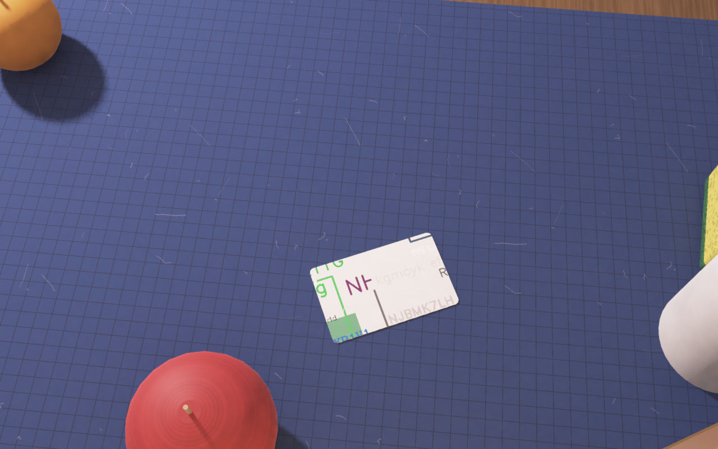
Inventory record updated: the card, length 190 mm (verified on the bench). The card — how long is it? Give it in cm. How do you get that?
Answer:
True size: about 19.0 cm (given)
No estimate is needed, so the answer is 19.0 cm.
